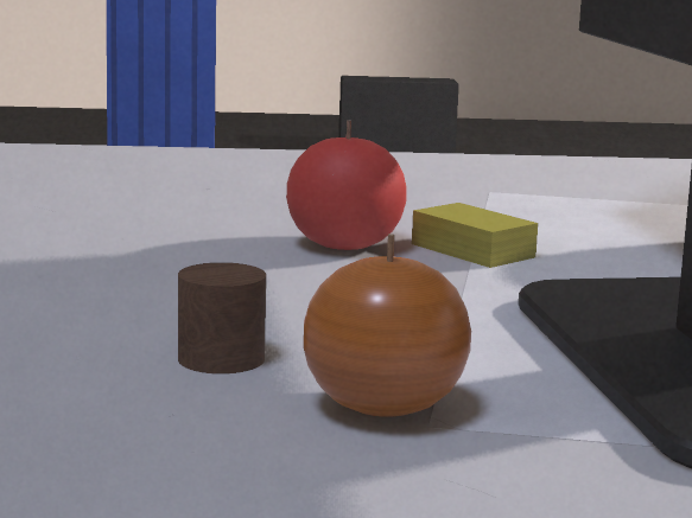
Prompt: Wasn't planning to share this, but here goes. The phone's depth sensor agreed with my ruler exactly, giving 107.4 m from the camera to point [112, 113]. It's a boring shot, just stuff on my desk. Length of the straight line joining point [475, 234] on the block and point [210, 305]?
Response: 8.8 inches

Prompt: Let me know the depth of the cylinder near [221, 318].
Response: Its depth is about 21.5 inches.

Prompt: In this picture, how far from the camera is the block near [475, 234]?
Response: Its depth is about 28.7 inches.

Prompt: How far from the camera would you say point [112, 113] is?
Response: About 107.4 inches, going by the photo. Is 107.4 m a typo?

